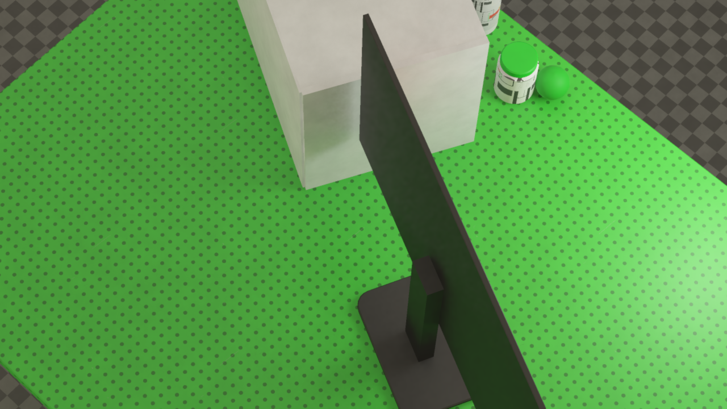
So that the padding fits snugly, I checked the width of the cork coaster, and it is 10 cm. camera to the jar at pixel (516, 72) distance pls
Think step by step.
True size ≈ 6.4 cm
Edges: (496, 68), (536, 76)
Size in pixels = √((536 - 496)² + (76 - 68)²) = 41 px
Focal length ≈ 1760 px
Distance = focal length × true size / size in pixels = 1760 × 6.4 / 41 = 274.7 cm
